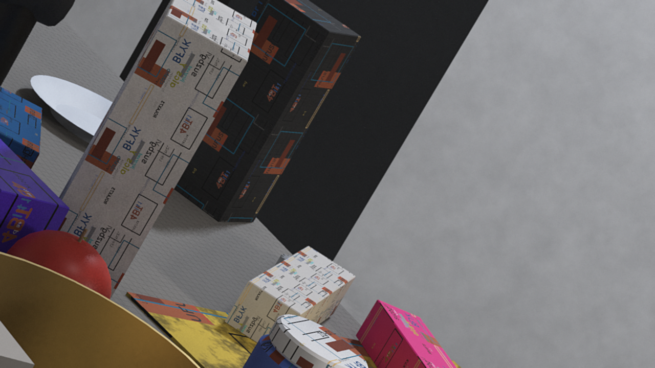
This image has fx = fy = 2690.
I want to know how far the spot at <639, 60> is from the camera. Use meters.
That's 4.6 metres.
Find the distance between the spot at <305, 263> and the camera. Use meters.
That's 2.2 metres.
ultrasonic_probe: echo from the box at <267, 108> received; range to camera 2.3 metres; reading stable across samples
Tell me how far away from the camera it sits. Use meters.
2.3 metres, as you mentioned.
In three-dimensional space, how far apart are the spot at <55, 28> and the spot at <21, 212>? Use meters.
It comes to 0.8 metres.
